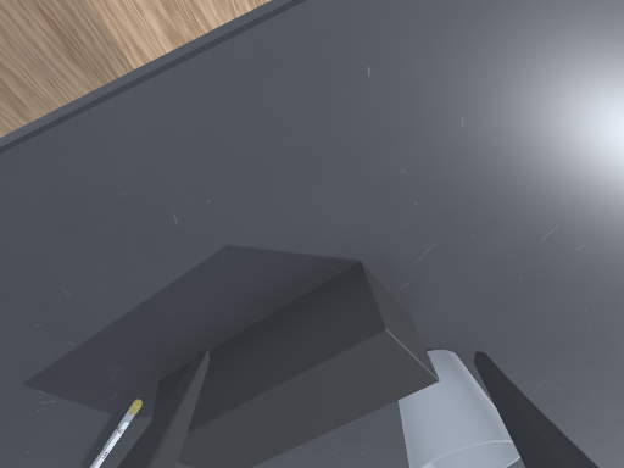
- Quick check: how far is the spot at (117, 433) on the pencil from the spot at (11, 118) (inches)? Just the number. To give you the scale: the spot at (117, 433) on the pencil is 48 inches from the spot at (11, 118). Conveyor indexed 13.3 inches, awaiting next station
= 48
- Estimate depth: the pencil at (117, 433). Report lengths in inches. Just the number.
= 15.6
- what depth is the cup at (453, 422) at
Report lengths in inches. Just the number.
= 13.2
